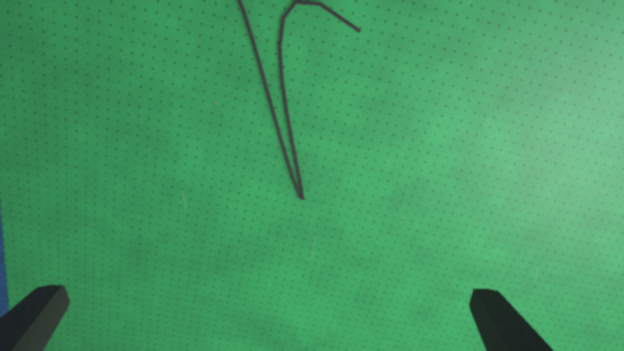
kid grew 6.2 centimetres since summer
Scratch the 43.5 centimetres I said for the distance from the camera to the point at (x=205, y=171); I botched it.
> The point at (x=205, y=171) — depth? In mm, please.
387mm
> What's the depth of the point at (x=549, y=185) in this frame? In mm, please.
390mm
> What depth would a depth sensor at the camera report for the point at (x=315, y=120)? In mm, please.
366mm
